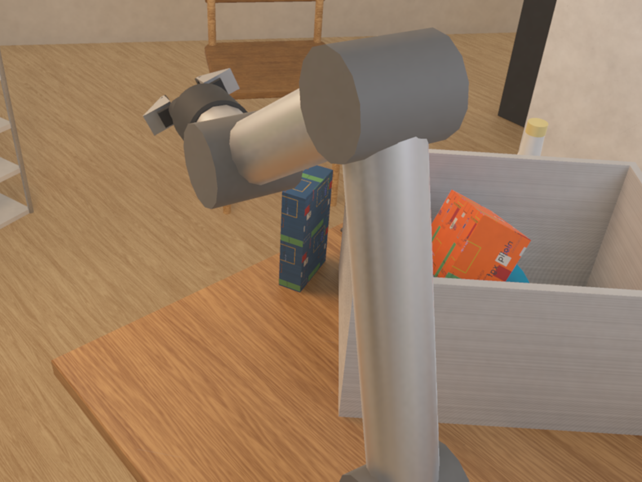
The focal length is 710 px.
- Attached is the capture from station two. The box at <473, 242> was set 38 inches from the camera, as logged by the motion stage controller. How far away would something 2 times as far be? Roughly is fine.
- 76 inches
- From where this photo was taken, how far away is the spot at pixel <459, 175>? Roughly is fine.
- 48 inches
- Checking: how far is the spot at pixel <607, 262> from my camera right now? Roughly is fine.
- 49 inches
